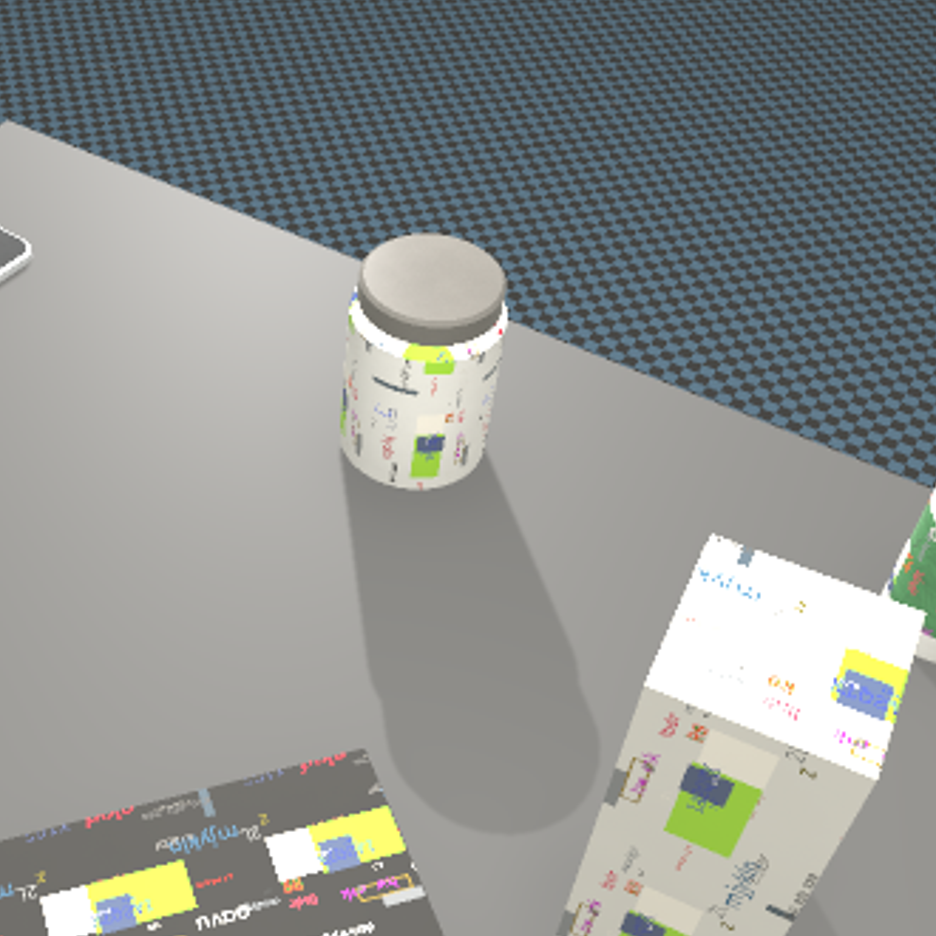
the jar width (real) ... 6.9 cm
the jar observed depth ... 67.1 cm
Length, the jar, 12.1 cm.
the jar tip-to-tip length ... 12.1 cm
